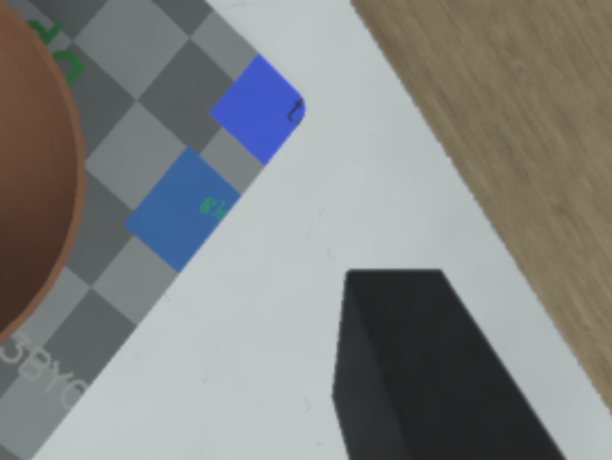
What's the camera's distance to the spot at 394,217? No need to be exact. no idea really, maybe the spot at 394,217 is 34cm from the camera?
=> around 42cm
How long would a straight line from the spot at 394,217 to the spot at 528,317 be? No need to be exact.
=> around 9cm
